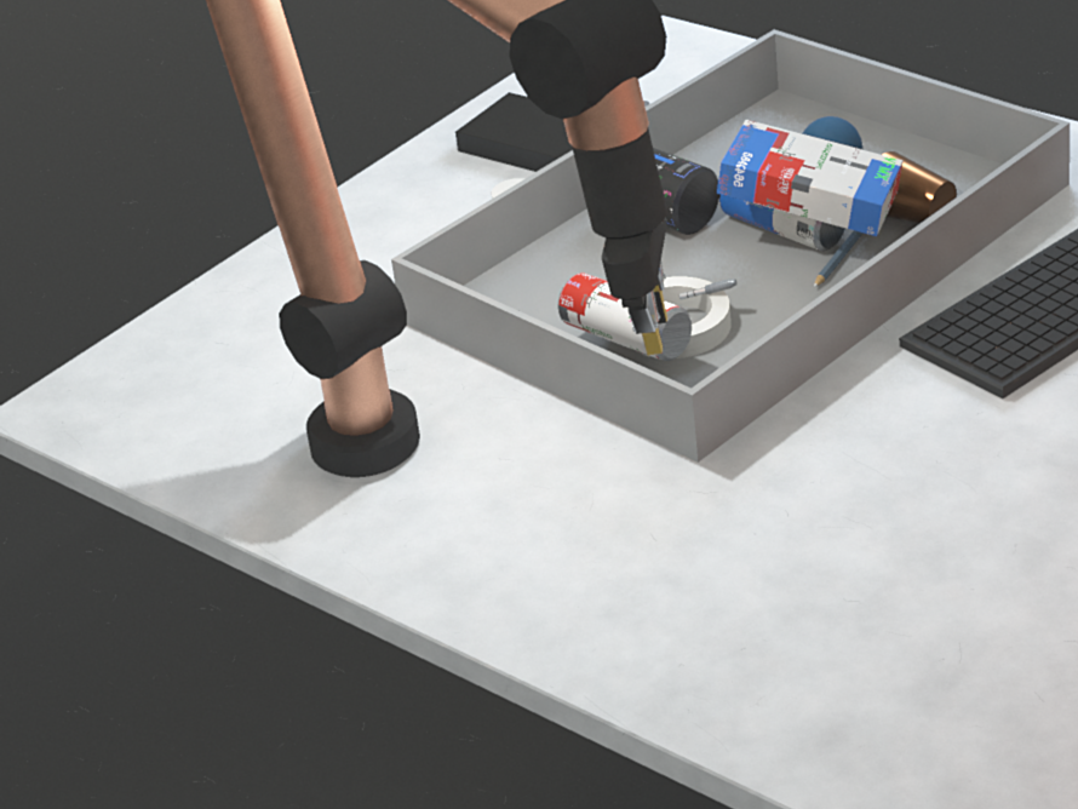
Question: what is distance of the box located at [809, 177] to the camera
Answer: 2.35 m.

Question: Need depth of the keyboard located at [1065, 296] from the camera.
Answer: 2.28 m.

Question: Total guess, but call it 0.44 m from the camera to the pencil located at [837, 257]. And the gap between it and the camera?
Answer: 2.39 m.

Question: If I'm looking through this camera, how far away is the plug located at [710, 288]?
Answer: 2.31 m.

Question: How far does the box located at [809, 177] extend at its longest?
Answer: 0.17 m.

